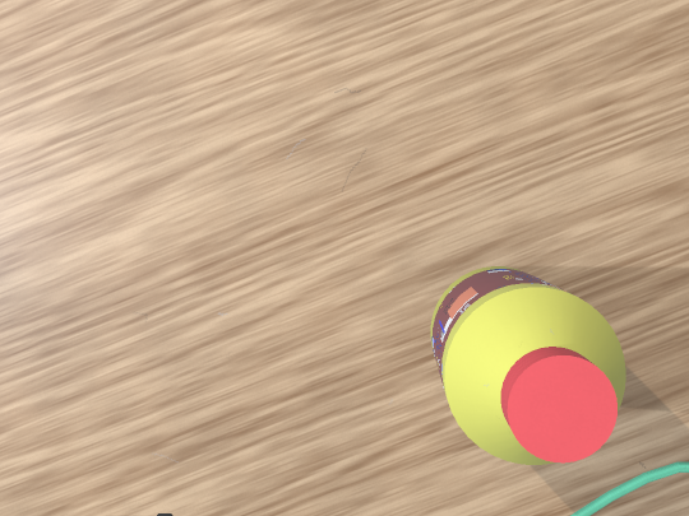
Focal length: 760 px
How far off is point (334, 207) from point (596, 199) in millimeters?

115 mm

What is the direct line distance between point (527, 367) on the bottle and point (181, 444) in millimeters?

198 mm

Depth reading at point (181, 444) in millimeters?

348 mm

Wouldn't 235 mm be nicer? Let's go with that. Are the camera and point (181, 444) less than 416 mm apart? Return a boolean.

true

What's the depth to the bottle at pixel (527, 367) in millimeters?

204 mm

